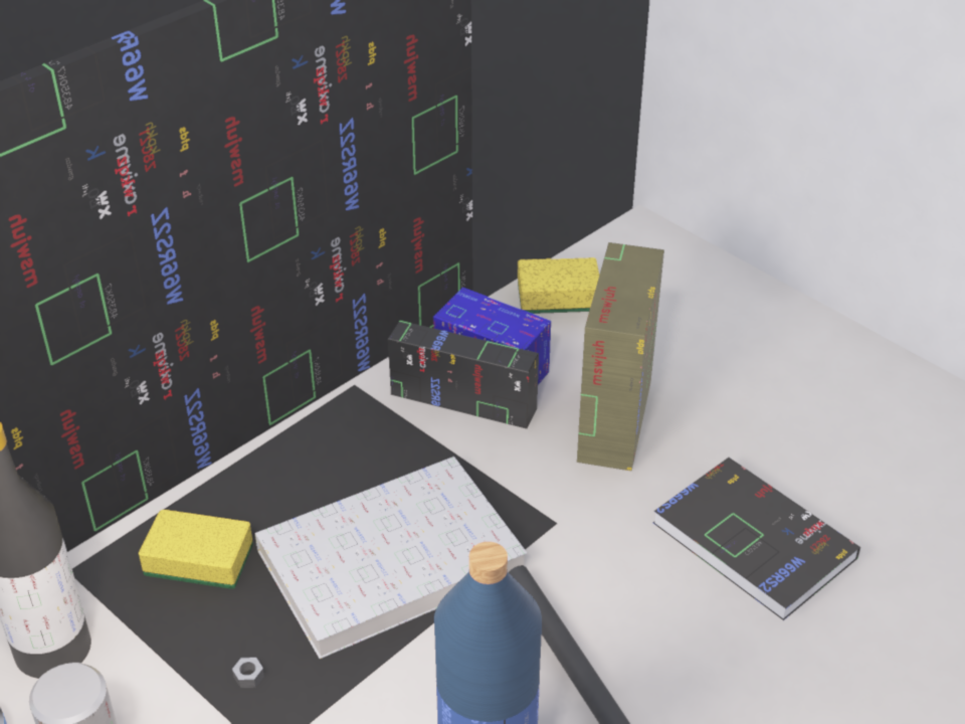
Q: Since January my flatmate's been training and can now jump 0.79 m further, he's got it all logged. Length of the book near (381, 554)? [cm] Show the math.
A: Distance from the camera ≈ 150.1 cm
Edge pixels: (284, 597), (493, 507)
Size in the image = √((493 - 284)² + (597 - 507)²) = 228 px
Focal length ≈ 1440 px
True size = distance from the camera · size in the image / focal length = 150.1 · 228 / 1440 = 23.8 cm
